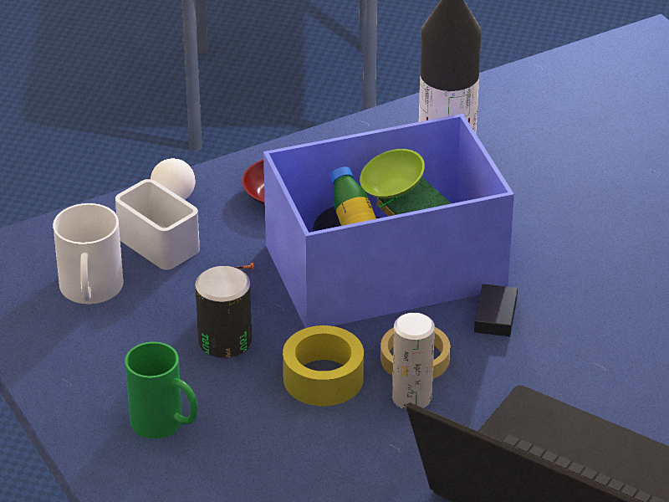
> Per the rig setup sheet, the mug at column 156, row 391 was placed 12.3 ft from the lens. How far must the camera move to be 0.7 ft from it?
11.6 ft
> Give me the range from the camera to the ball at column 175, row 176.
14.1 ft
